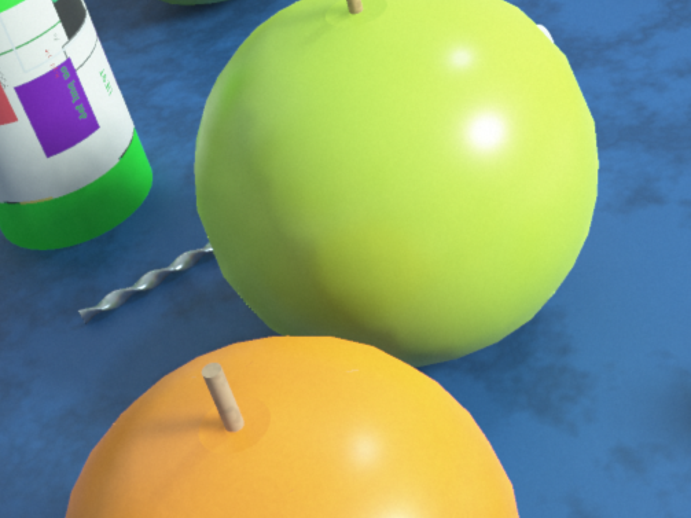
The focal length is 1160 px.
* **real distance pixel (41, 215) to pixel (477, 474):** 166mm.
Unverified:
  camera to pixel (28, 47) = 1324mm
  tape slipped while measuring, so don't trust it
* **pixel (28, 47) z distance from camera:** 258mm.
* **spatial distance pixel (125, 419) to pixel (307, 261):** 47mm.
